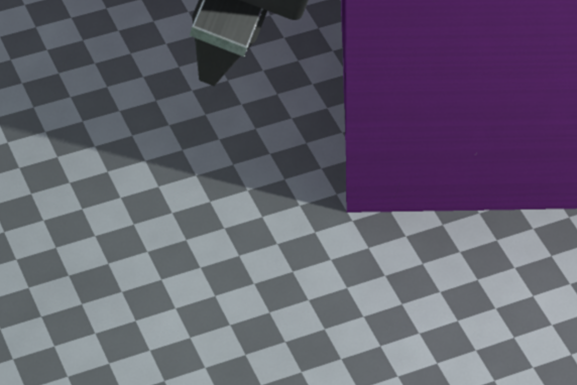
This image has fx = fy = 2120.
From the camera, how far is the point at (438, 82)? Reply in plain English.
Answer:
The point at (438, 82) sits 101.1 centimetres from the camera.
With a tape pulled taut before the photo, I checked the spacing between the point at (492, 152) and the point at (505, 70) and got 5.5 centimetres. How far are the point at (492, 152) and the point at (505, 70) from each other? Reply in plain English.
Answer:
Measured in 3D, the distance from the point at (492, 152) to the point at (505, 70) is 5.5 centimetres.
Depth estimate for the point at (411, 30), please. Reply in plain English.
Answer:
The depth at the point at (411, 30) is 98.8 centimetres.
